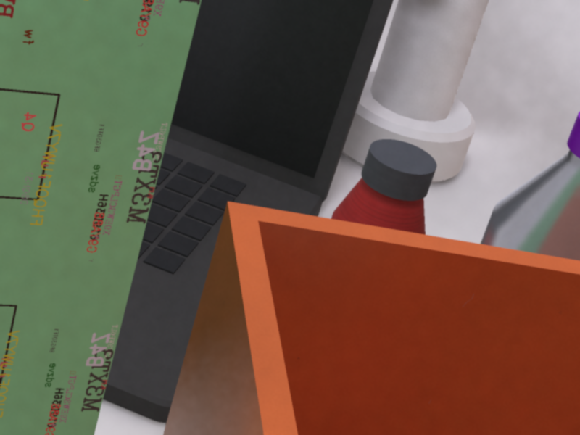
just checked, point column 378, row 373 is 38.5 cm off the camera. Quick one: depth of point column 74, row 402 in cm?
28.4 cm
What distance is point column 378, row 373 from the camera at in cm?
38.5 cm
